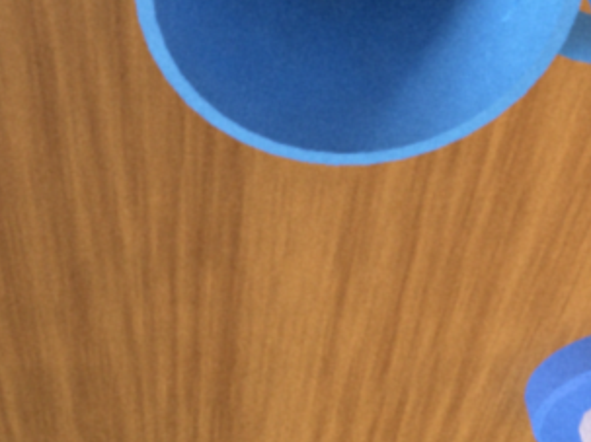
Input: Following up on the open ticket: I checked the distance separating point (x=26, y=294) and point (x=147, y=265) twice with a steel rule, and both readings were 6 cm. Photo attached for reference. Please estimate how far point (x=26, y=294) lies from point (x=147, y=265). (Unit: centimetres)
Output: 6
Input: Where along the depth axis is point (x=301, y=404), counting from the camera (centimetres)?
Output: 47
